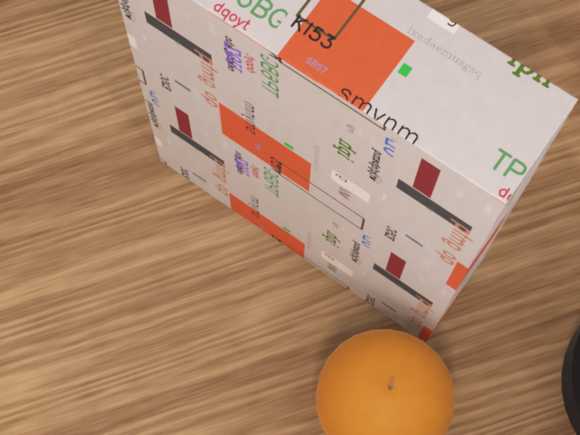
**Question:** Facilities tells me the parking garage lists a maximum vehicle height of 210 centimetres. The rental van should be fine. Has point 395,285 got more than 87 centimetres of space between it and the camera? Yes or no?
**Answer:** No.

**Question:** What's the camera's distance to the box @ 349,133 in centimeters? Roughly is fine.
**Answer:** 54

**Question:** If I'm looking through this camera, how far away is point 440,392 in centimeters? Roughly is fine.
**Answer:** 69

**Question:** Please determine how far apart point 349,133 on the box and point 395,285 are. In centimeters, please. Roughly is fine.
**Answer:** 18

